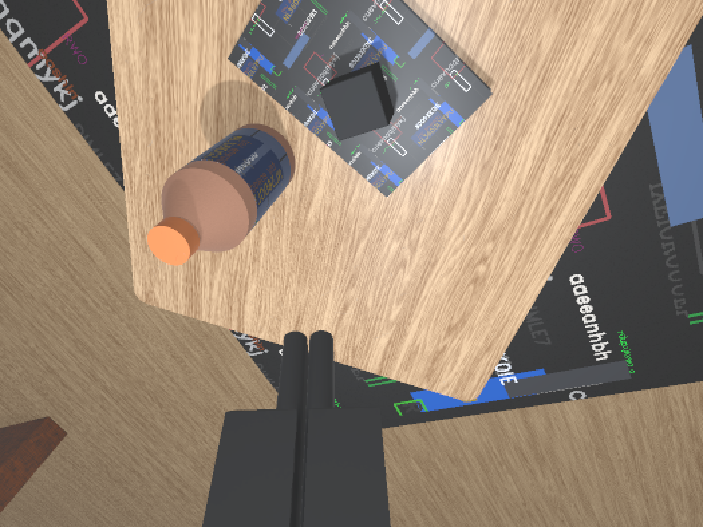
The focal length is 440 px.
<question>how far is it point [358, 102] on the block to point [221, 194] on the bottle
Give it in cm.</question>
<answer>11.9</answer>
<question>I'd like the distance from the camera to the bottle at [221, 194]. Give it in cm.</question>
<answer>30.3</answer>
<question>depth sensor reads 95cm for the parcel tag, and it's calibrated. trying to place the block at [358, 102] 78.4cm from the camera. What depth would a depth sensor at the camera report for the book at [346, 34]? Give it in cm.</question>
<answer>32.8</answer>
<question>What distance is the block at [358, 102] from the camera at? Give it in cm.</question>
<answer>31.5</answer>
